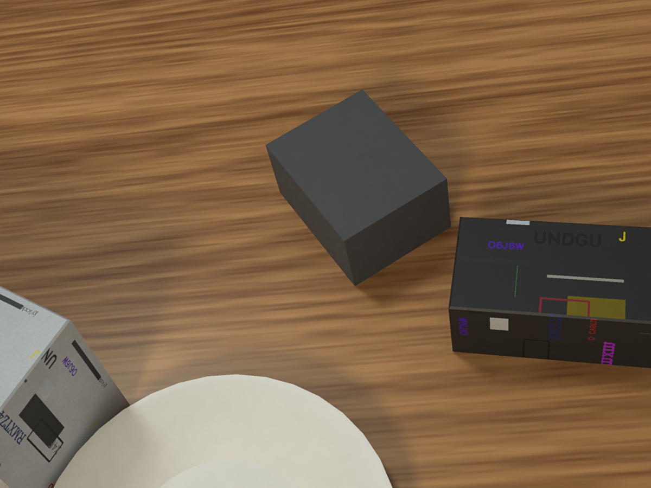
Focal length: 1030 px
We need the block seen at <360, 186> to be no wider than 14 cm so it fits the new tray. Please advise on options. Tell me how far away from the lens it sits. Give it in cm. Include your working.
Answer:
Actual size ≈ 6.4 cm
Edges: (302, 220), (418, 148)
Apparent size = √((418 - 302)² + (220 - 148)²) = 137 px
Depth = focal length × actual size / apparent size = 1030 × 6.4 / 137 = 48.1 cm
